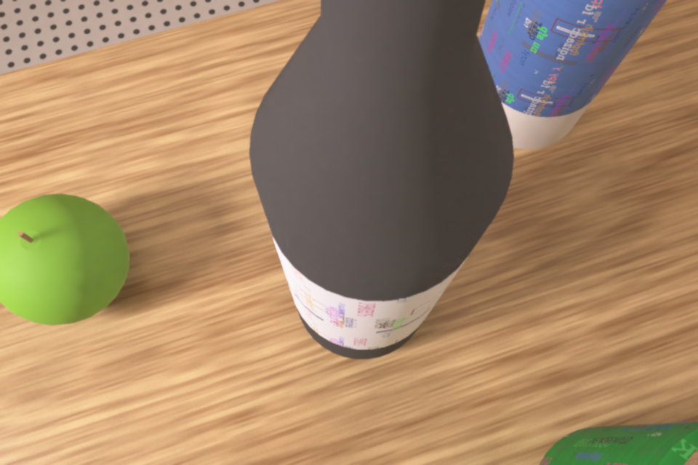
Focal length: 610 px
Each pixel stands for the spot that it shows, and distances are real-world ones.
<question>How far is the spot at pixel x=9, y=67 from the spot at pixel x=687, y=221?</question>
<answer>147.7 cm</answer>
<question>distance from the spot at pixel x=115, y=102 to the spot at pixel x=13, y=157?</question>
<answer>7 cm</answer>
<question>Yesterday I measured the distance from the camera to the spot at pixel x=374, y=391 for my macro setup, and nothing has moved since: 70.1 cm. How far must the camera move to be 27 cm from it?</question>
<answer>43.1 cm</answer>
